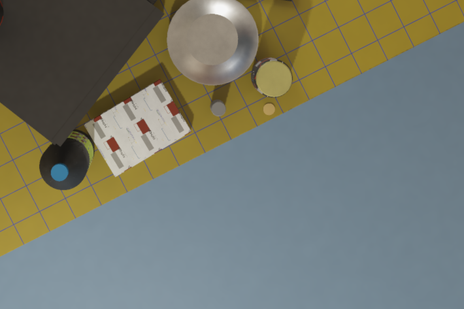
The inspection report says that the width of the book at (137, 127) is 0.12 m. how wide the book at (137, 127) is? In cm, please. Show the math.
Physical size = 12.0 cm (given)
So the width is 12.0 cm.
